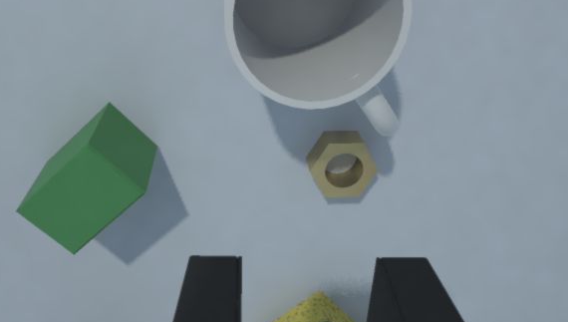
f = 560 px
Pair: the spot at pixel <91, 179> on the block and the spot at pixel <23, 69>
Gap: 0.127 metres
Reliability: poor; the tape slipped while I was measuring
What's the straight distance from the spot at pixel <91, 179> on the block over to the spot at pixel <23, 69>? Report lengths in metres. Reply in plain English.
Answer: From the spot at pixel <91, 179> on the block to the spot at pixel <23, 69> it is 0.076 metres.
